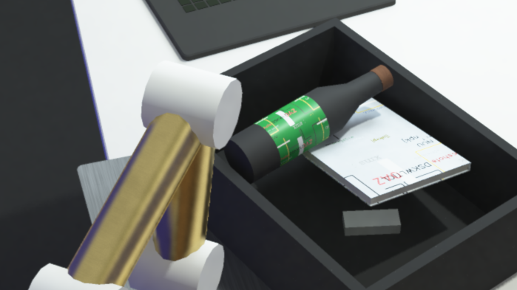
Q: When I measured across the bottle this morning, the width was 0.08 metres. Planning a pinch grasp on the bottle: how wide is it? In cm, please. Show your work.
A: Actual span = 8.0 cm (as stated)
So the width is 8.0 cm.
